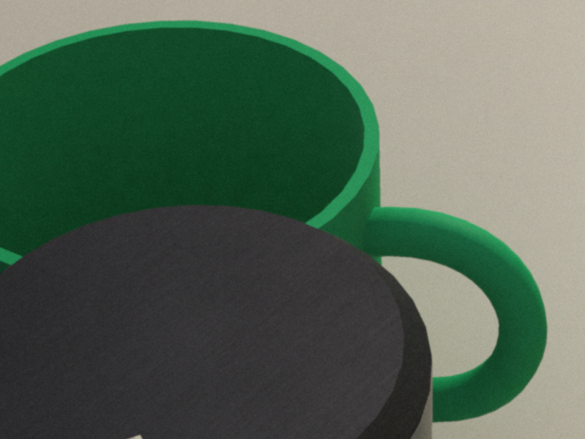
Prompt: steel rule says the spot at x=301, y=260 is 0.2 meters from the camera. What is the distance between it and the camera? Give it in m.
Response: 0.2

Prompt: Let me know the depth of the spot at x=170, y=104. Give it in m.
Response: 0.3

